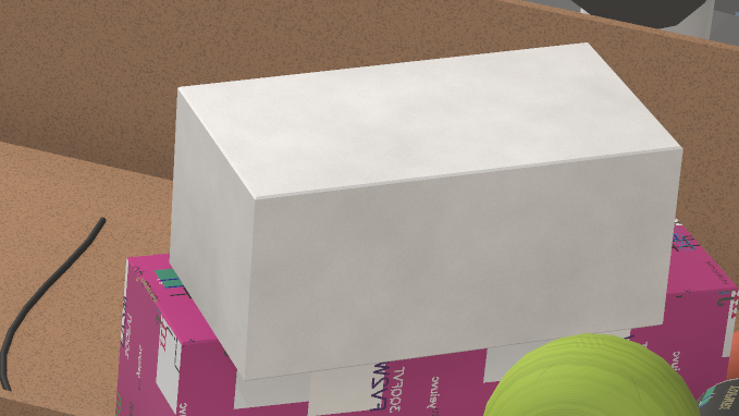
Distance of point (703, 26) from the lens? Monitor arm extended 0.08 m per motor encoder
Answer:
Relative to the camera, point (703, 26) sits at a depth of 1.77 m.
